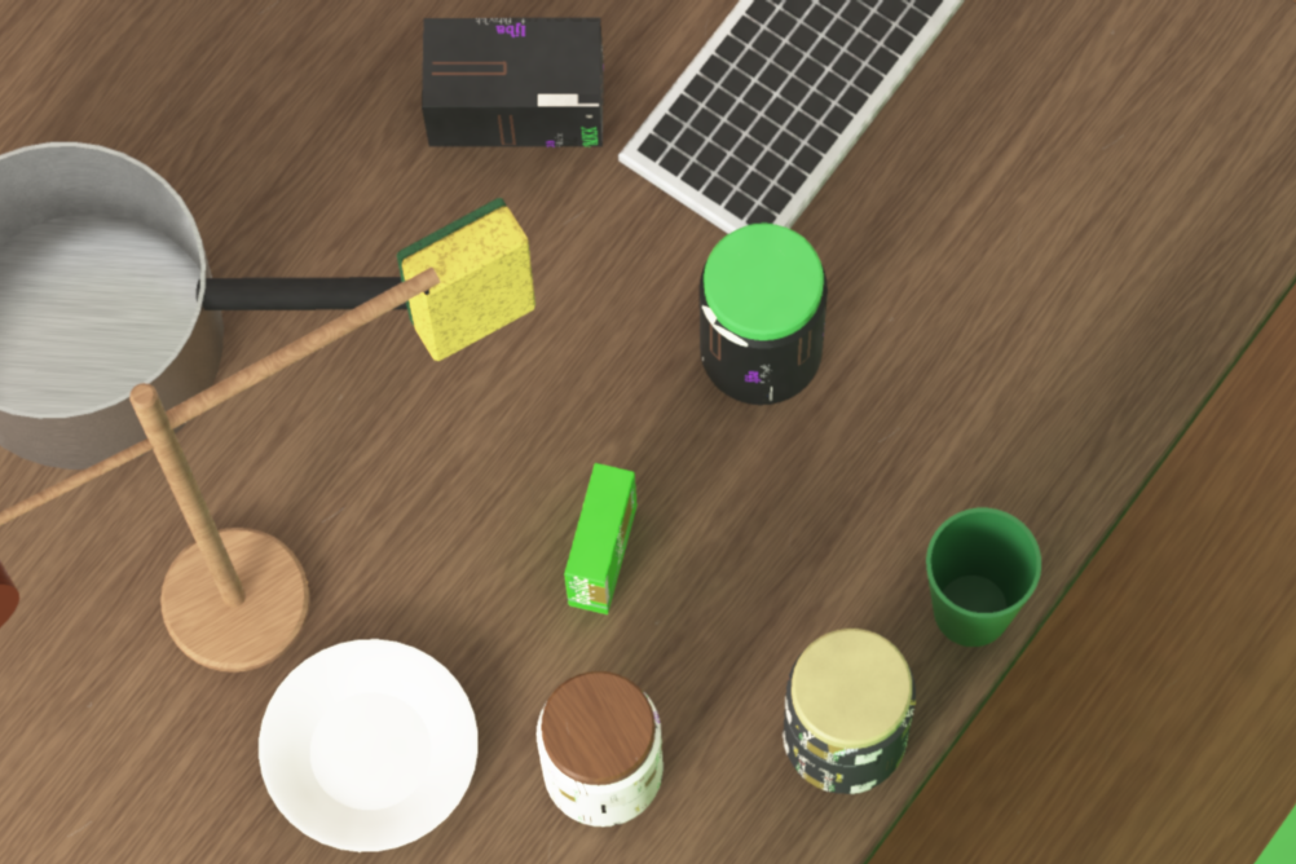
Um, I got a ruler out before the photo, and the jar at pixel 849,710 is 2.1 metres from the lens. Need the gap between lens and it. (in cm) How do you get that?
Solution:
Distance ≈ 210.0 cm (from the question)
So the depth is 210.0 cm.
